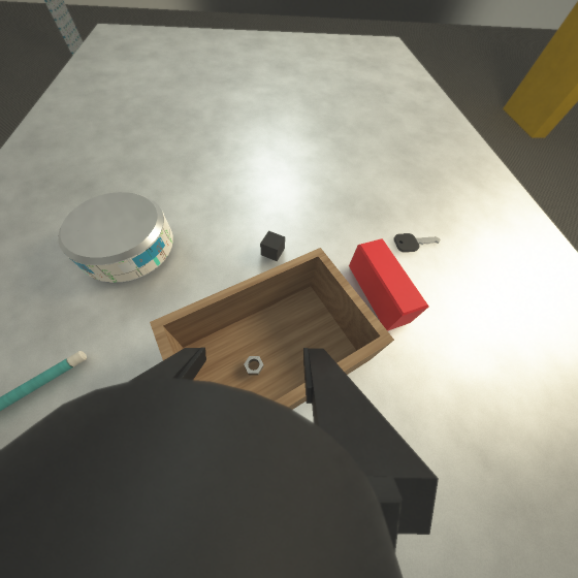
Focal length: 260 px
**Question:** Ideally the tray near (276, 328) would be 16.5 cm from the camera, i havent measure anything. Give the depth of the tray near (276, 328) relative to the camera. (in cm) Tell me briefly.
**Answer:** The camera sees the tray near (276, 328) at a depth of 21.8 cm.

